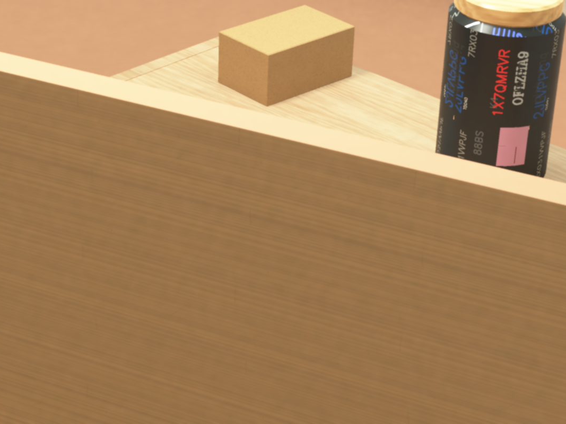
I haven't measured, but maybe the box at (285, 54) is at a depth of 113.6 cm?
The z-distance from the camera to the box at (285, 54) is 131.2 cm.
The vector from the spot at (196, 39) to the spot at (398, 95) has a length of 279.6 cm.
